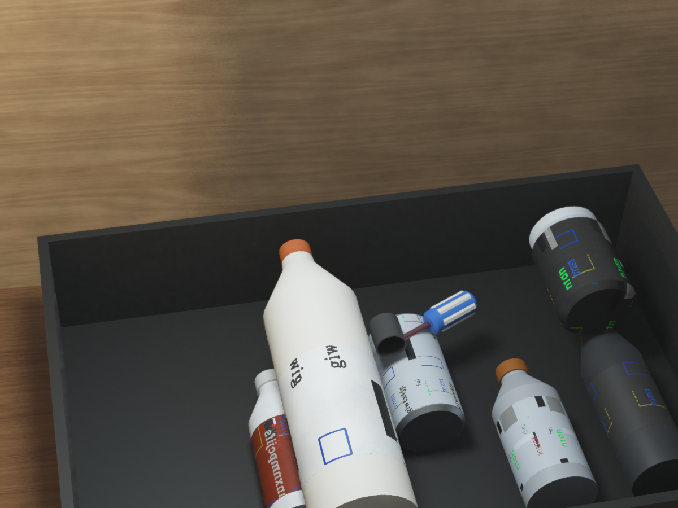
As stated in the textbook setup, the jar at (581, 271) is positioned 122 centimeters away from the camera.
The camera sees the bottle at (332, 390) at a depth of 109 centimeters.
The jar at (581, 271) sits 122 centimeters from the camera.
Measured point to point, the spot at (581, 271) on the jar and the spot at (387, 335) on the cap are 18 centimeters apart.
